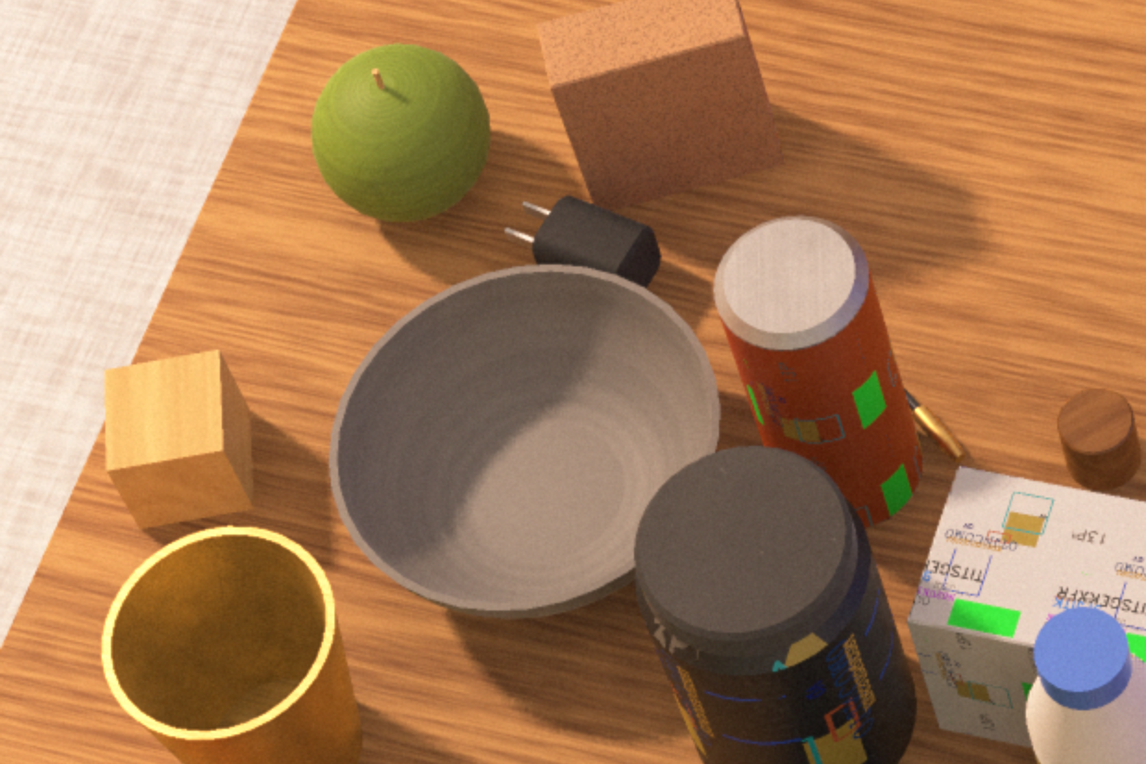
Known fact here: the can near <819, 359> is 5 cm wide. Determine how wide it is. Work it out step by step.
Physical span ≈ 5.0 cm (your figure)
No estimate is needed, so the answer is 5.0 cm.
